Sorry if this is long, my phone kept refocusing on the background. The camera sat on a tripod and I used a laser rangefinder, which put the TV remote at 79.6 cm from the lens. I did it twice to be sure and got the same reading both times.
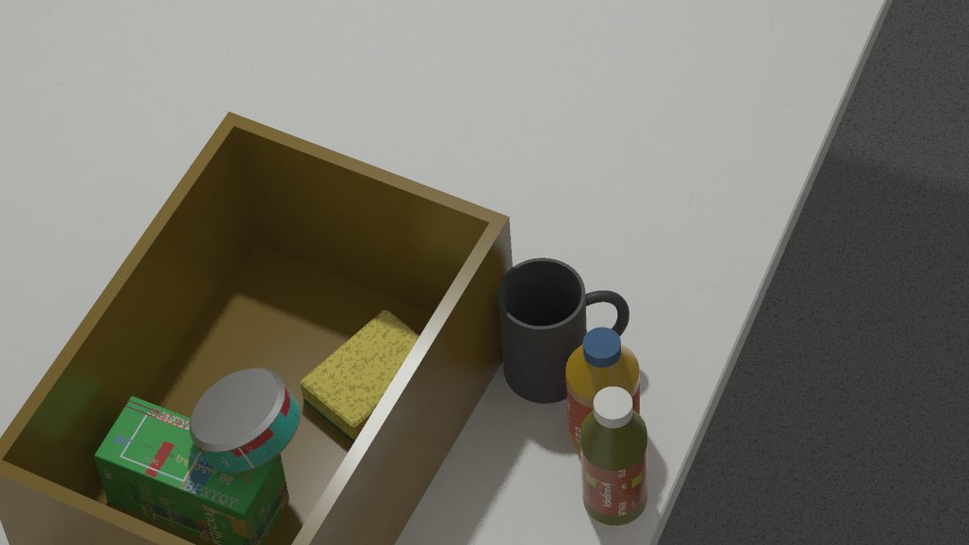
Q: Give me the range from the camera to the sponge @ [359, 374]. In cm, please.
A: 232 centimeters
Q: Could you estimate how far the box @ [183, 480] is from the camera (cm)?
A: 222 centimeters
